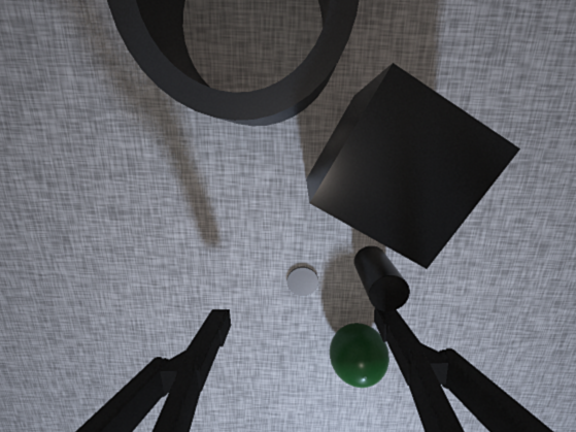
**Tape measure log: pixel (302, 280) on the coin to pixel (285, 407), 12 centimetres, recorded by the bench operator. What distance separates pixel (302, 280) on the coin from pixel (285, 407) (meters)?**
0.12 m

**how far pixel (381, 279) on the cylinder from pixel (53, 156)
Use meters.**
0.212 m

